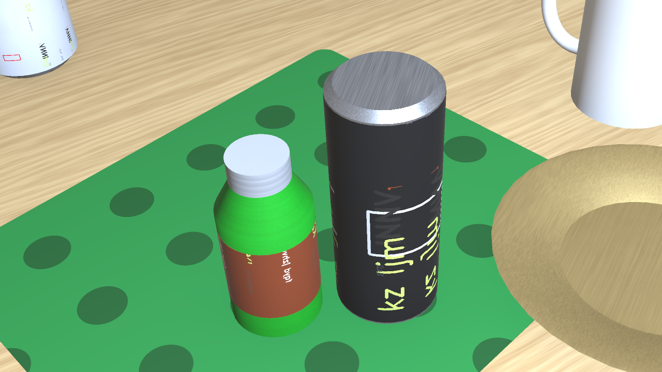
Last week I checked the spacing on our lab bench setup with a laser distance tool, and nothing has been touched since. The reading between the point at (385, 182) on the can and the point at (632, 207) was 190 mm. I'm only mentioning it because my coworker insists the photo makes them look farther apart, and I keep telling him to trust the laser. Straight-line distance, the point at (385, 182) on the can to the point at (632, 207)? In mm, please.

190

